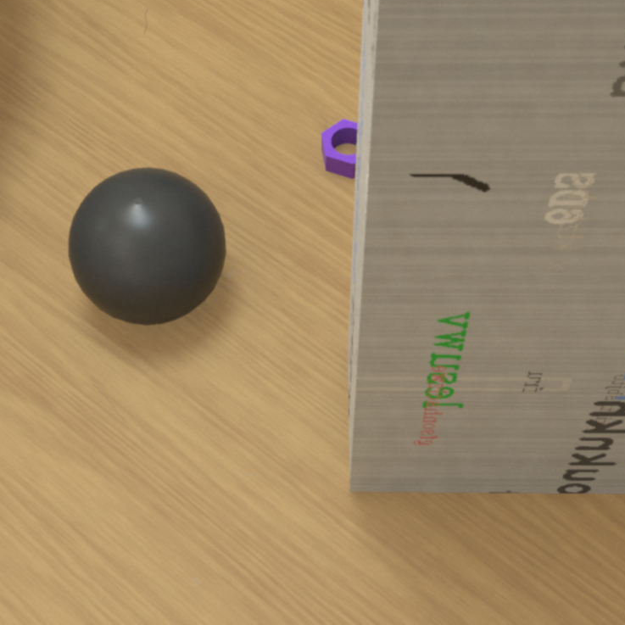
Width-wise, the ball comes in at 1.4 inches.
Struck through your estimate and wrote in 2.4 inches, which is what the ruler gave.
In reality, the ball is 2.4 inches wide.
